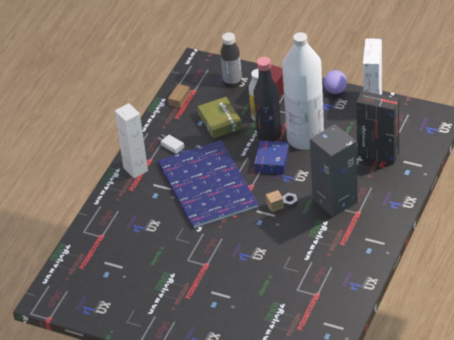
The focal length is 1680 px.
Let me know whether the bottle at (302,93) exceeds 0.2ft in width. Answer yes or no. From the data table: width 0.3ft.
Yes
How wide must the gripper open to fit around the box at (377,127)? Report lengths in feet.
0.3ft
